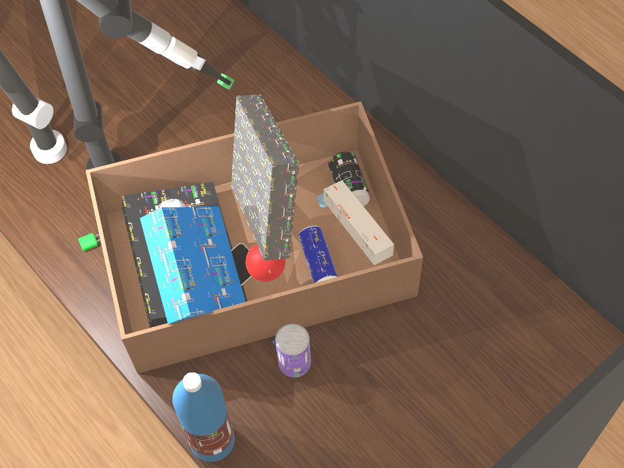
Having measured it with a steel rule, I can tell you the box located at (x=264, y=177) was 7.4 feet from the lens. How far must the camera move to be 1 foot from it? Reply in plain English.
Going by the figure you gave, it's 6.4 feet.
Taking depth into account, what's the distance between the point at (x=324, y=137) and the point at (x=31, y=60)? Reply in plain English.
As the crow flies, the point at (x=324, y=137) to the point at (x=31, y=60) is 3.1 feet.
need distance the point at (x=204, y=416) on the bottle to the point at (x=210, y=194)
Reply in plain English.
As the crow flies, the point at (x=204, y=416) on the bottle to the point at (x=210, y=194) is 2.3 feet.
